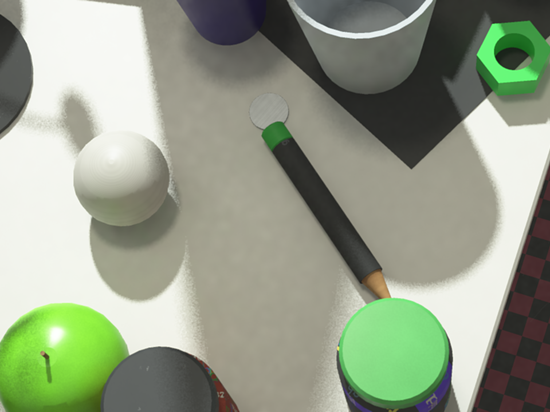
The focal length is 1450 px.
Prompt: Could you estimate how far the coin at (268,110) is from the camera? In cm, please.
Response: 88.7 centimetres

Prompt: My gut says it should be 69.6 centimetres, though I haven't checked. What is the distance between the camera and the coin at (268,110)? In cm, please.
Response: 88.7 centimetres

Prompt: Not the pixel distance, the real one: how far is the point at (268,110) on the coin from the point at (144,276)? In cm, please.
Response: 12.7 centimetres

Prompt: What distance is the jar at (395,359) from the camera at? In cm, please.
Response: 73.5 centimetres

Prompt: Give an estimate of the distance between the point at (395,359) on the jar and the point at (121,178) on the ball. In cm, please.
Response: 19.8 centimetres

